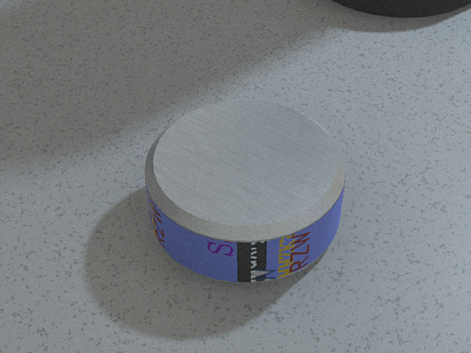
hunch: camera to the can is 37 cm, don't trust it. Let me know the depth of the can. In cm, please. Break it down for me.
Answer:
Real size ≈ 8.0 cm
Edge pixels: (146, 191), (343, 191)
Apparent size = 343 - 146 = 197 px
Focal length ≈ 740 px
Distance = focal length * real size / apparent size = 740 * 8.0 / 197 = 30.1 cm
